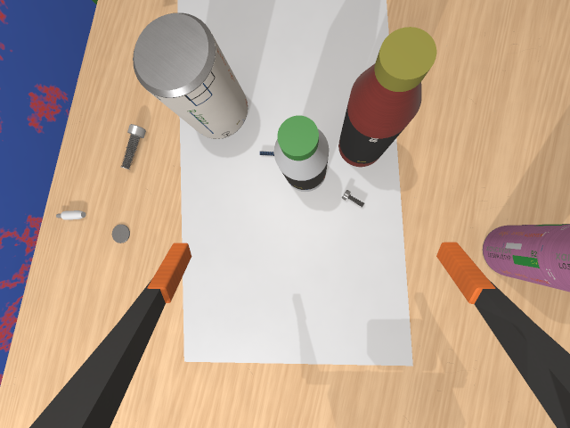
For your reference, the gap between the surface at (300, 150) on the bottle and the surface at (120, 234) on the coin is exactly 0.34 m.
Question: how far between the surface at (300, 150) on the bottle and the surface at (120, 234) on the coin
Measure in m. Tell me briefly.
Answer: 0.34 m

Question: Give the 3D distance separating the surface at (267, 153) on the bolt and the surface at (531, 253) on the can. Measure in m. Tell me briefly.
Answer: 0.329 m

